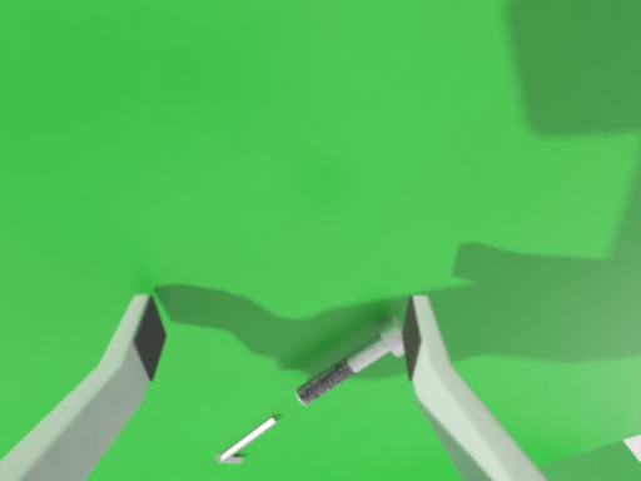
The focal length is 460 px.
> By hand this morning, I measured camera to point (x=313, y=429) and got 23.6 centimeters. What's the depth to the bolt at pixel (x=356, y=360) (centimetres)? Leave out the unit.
17.9
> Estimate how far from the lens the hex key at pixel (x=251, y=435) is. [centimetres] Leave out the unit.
21
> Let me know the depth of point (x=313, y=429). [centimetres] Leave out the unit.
23.6
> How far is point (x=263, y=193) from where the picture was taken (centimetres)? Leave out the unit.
11.7
